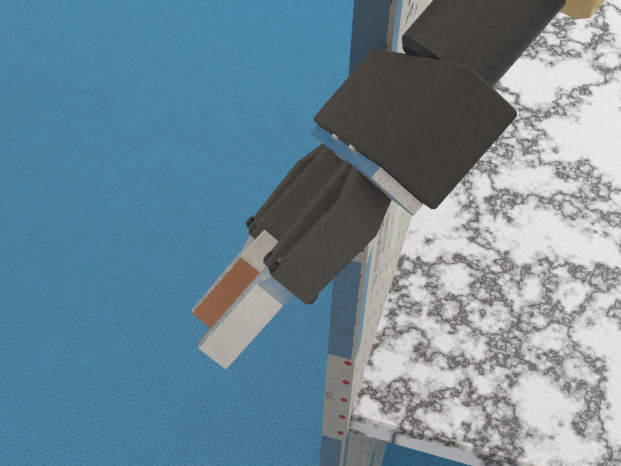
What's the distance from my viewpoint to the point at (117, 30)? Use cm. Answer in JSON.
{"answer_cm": 239.5}
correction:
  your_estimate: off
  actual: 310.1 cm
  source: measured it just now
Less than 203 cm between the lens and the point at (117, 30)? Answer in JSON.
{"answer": false}
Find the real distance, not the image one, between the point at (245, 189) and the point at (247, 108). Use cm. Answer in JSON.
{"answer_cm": 31.2}
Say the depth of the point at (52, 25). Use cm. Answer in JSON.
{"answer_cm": 310.8}
